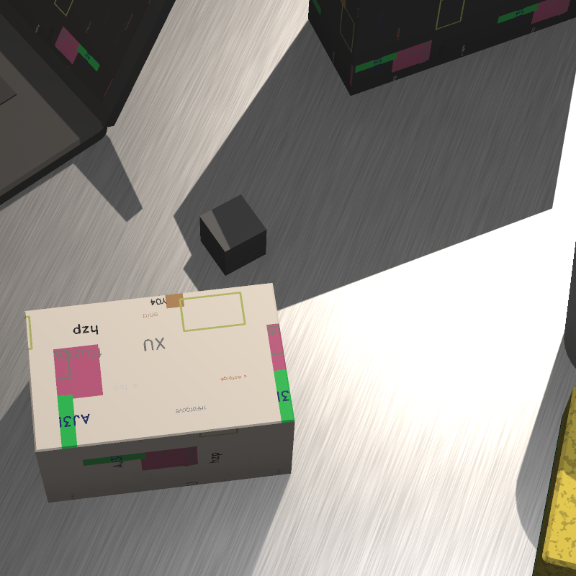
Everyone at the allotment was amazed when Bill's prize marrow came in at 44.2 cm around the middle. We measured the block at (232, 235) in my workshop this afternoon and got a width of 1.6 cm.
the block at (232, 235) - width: 1.6 cm.
